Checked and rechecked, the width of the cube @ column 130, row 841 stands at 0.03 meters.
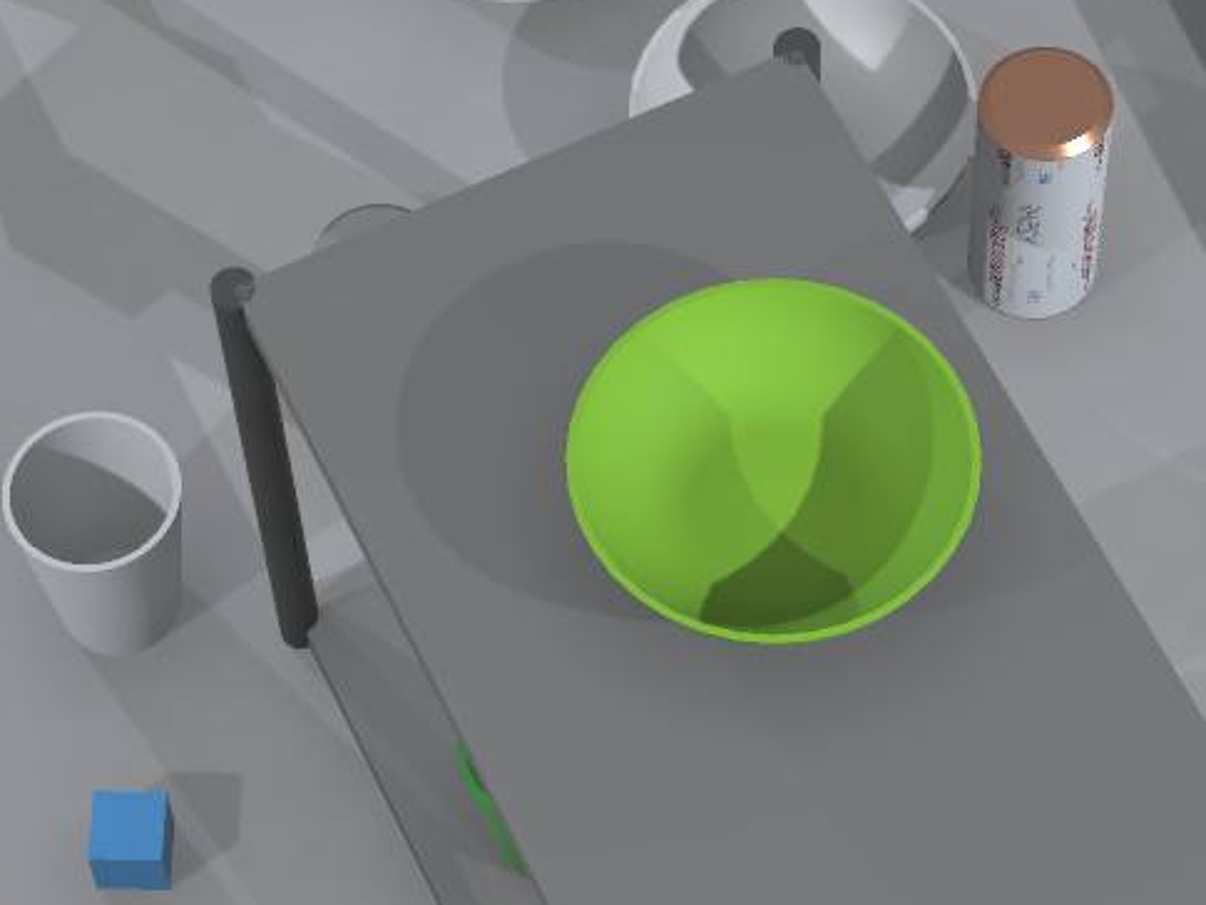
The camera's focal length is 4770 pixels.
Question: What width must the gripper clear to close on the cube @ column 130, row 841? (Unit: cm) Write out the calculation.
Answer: Physical size = 3.0 cm (given)
No estimate is needed, so the answer is 3.0 cm.
